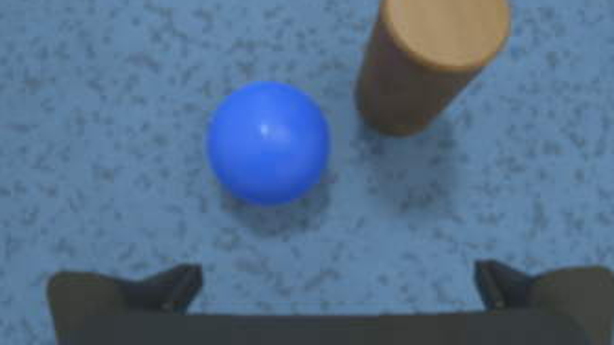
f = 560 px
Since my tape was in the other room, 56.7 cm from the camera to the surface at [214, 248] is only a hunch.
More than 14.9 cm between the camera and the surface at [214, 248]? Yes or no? yes
